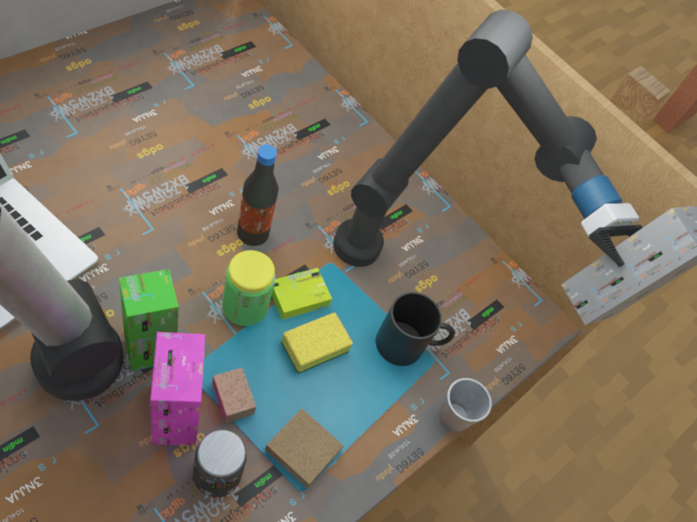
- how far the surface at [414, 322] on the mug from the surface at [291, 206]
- ~13 in
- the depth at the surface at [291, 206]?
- Roughly 56.1 in.
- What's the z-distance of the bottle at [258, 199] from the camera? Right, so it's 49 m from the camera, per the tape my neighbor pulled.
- Roughly 48.9 in. The 49 m figure must have the wrong number or unit.
